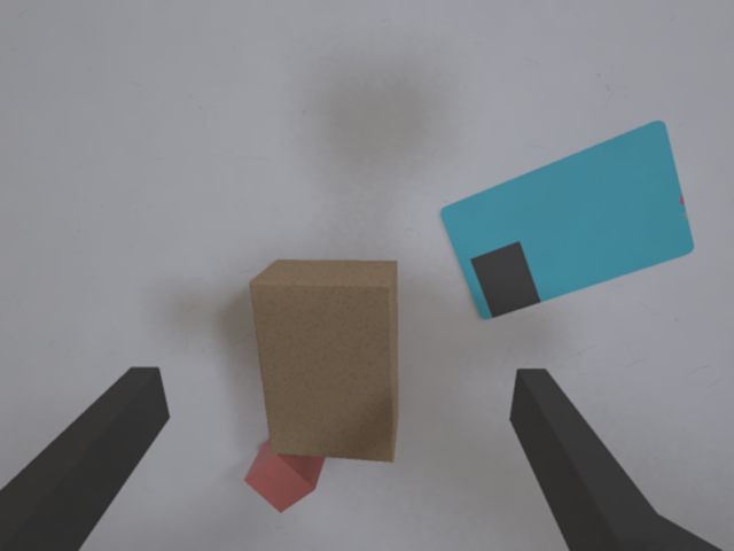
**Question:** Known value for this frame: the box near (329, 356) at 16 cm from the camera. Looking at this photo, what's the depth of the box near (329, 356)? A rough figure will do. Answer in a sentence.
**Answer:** The camera sees the box near (329, 356) at a depth of 16 cm.

